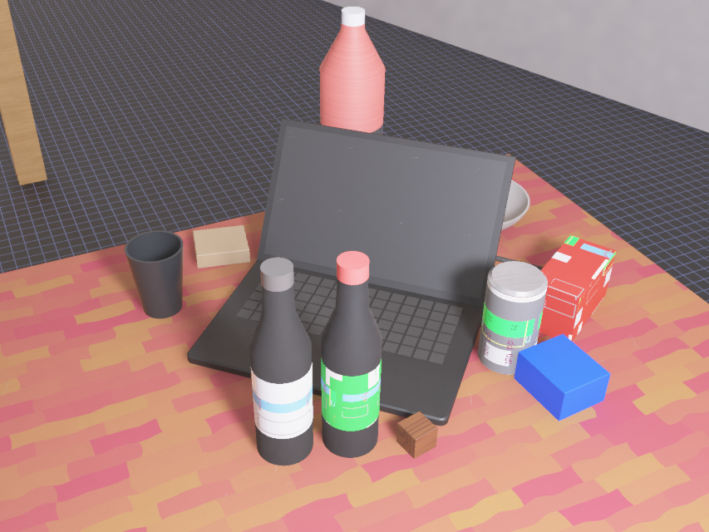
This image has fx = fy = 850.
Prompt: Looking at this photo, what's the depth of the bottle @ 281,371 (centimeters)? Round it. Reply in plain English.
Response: About 80 centimeters.

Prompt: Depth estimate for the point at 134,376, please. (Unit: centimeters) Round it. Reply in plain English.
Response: It's about 98 centimeters away.

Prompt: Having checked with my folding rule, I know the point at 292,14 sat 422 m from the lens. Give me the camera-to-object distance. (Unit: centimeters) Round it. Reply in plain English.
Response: 422 m can't be right. It looks like about 422 centimeters.

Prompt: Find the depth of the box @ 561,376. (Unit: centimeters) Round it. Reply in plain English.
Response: 93 centimeters.

